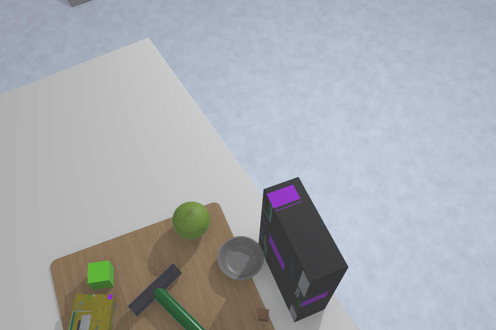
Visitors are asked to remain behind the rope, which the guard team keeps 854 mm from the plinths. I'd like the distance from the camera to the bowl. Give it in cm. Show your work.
True size ≈ 8.9 cm
Edge pixels: (217, 258), (263, 258)
Size in the image = 263 - 217 = 46 px
Focal length ≈ 460 px
Distance from the camera = focal length × true size / size in the image = 460 × 8.9 / 46 = 89.0 cm
